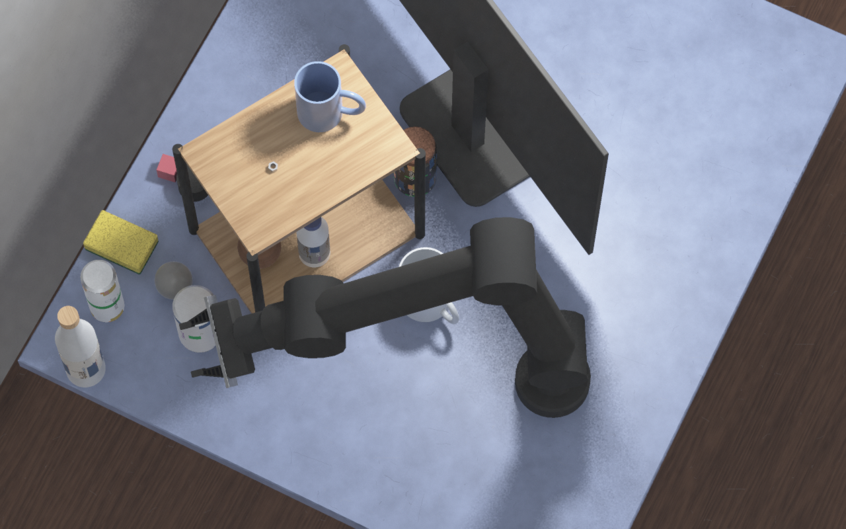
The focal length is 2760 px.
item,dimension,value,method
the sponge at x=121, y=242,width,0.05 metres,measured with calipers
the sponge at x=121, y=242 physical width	0.05 metres
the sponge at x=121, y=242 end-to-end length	0.07 metres
